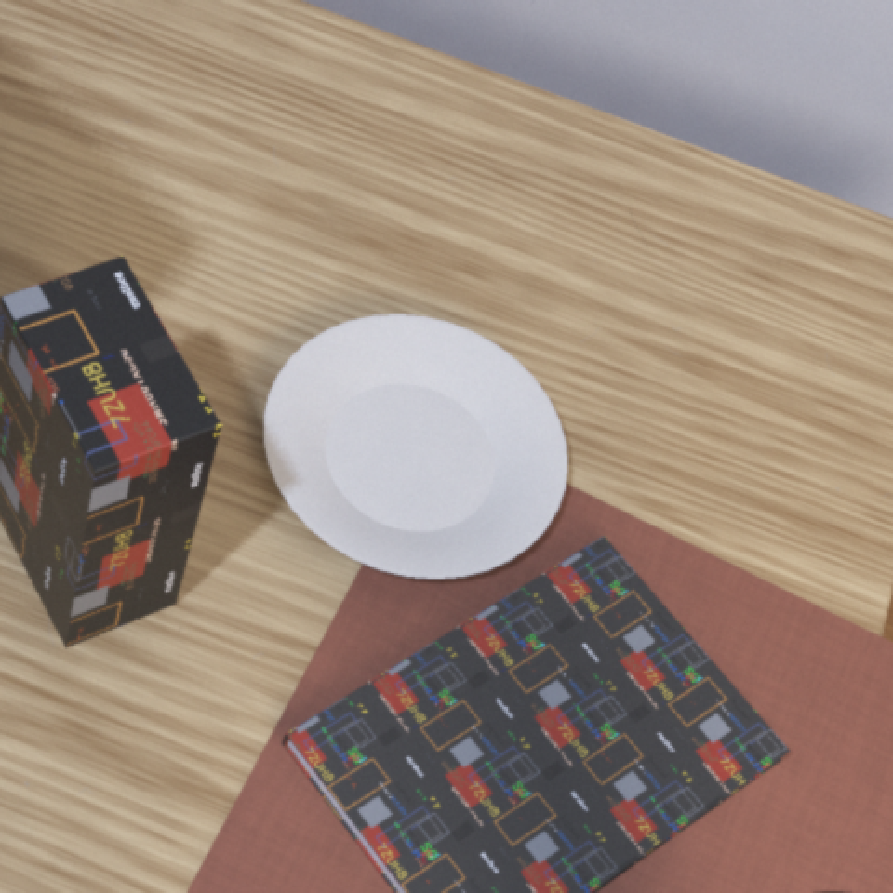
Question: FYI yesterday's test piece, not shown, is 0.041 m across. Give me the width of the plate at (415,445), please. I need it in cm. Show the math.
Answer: Depth ≈ 112.7 cm
Endpoints: (266, 446), (564, 446)
Size in the image = 564 - 266 = 298 px
Focal length ≈ 2120 px
Real size = depth · size in the image / focal length = 112.7 · 298 / 2120 = 15.8 cm
